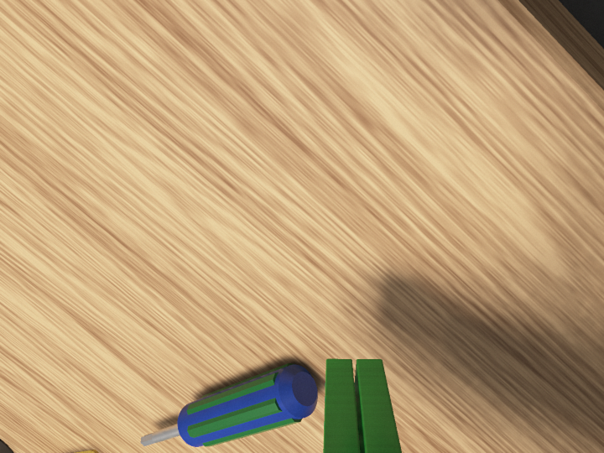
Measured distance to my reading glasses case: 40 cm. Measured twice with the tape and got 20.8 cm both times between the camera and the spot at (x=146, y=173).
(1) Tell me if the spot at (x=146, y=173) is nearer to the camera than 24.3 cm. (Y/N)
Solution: Y
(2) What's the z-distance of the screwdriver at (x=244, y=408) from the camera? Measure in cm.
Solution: 23.9 cm.
